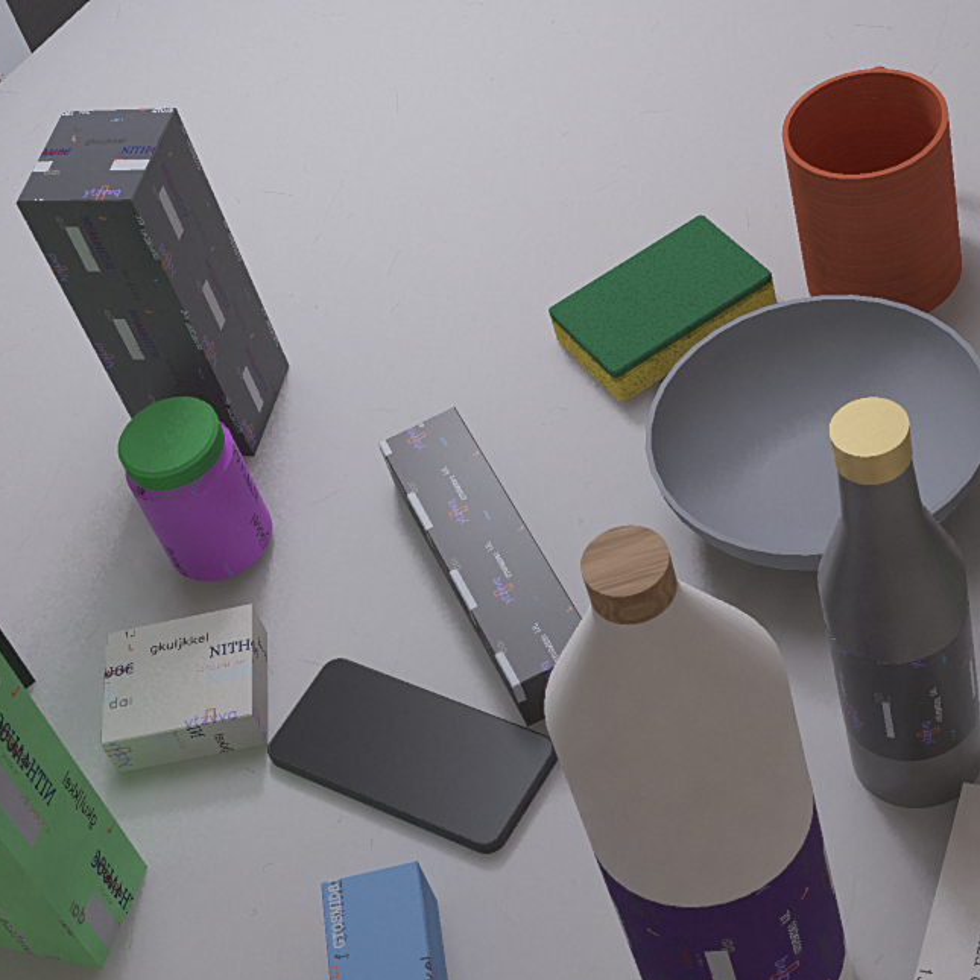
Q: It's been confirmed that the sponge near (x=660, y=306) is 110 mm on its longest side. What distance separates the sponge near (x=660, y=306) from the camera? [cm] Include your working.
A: True size = 11.0 cm (your figure)
Opposite edges: (577, 360), (747, 254)
Size in pixels = sqrt((747 - 577)^2 + (360 - 254)^2) = 200 px
Focal length ≈ 2140 px
Depth = focal length * true size / size in pixels = 2140 * 11.0 / 200 = 117.7 cm
